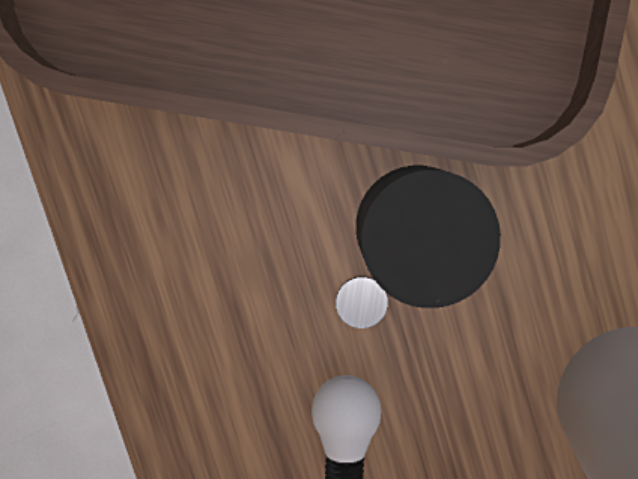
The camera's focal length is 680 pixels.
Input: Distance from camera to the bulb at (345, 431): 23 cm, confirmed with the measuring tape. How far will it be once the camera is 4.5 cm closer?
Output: 18.5 cm
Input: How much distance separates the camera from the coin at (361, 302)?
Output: 24.6 cm
